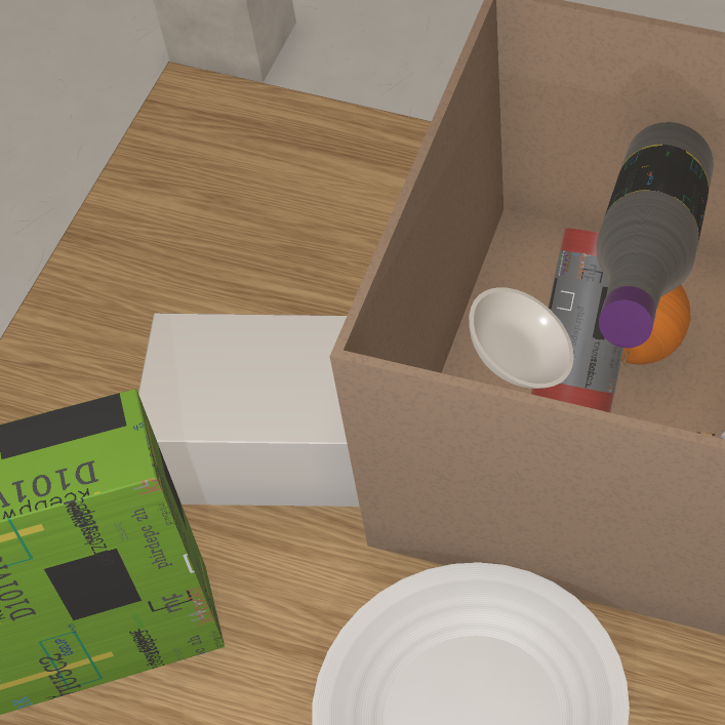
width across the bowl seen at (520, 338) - 0.075 meters
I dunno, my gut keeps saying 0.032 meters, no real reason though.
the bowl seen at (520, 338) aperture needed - 0.075 meters
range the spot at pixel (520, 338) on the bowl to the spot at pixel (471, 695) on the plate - 0.225 meters
